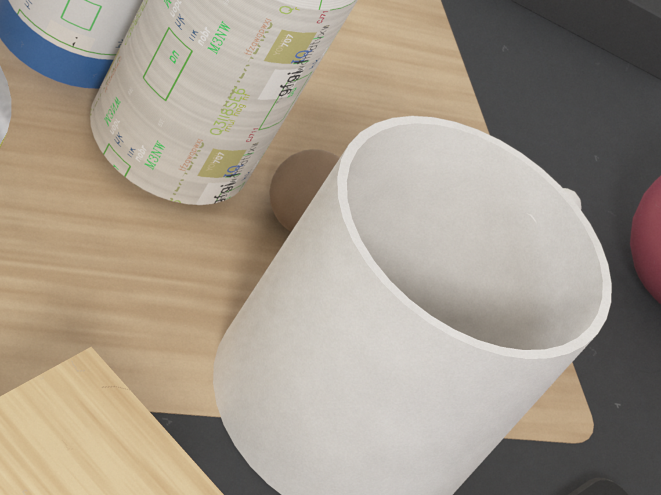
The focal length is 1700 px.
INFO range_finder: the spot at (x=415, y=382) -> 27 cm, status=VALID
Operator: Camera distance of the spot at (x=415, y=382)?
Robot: 27 cm
